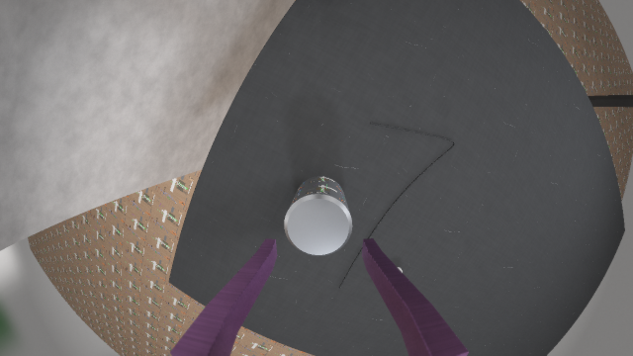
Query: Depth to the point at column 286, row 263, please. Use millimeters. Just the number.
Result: 368
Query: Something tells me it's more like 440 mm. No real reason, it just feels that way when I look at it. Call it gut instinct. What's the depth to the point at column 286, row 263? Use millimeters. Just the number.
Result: 368
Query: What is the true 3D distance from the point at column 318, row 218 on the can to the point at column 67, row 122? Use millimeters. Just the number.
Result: 518
